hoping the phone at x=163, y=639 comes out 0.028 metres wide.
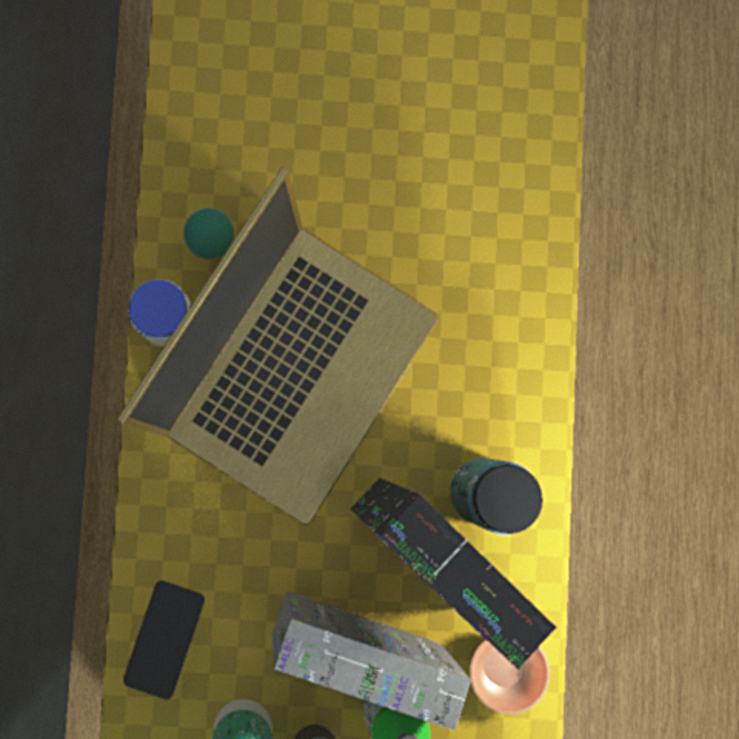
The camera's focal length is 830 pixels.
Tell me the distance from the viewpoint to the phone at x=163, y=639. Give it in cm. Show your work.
Physical span ≈ 6.8 cm
Edges: (138, 631), (188, 648)
Span in pixels = sqrt((188 - 138)^2 + (648 - 631)^2) = 53 px
Distance from the camera = focal length * physical span / span in pixels = 830 * 6.8 / 53 = 106.5 cm
